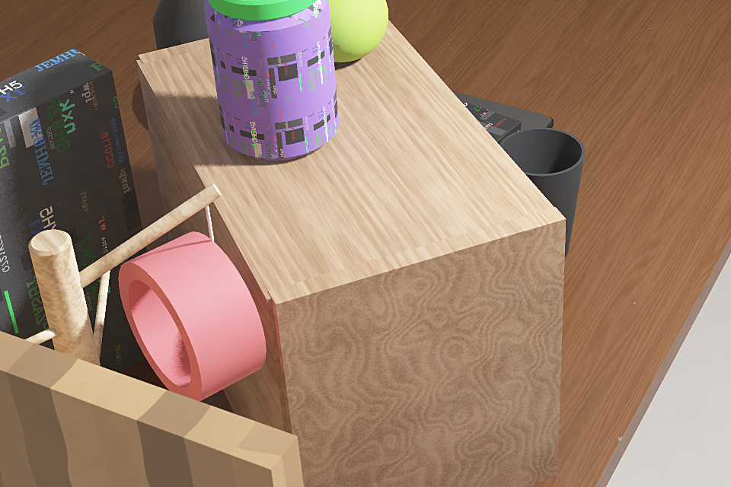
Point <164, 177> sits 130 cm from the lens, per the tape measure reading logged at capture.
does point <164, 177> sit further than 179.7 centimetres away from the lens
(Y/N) N.
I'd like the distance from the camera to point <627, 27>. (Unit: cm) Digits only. 180.3
